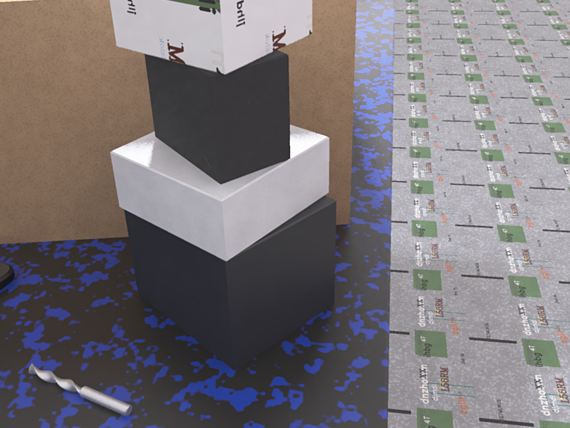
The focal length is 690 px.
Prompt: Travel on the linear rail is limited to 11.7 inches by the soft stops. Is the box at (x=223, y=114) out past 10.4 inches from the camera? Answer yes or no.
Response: Yes.

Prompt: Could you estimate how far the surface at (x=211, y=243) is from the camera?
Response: Approximately 13.3 inches.

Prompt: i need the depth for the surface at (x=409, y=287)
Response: Around 69.3 inches.

